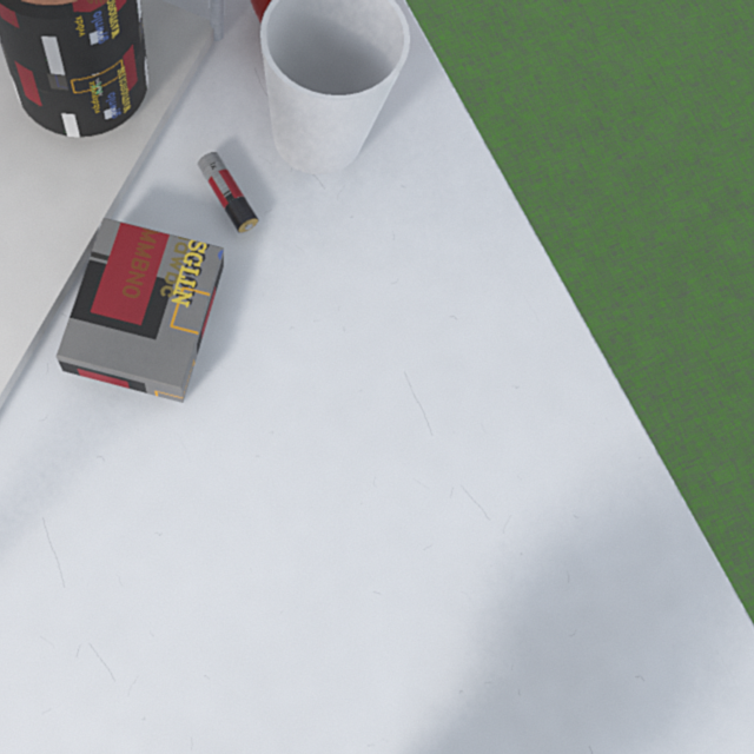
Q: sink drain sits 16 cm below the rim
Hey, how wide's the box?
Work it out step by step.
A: Distance ≈ 56.5 cm
Endpoints: (79, 290), (204, 327)
Size in pixels = sqrt((204 - 79)^2 + (327 - 290)^2) = 130 px
Focal length ≈ 1030 px
True size = distance * size in pixels / focal length = 56.5 * 130 / 1030 = 7.1 cm
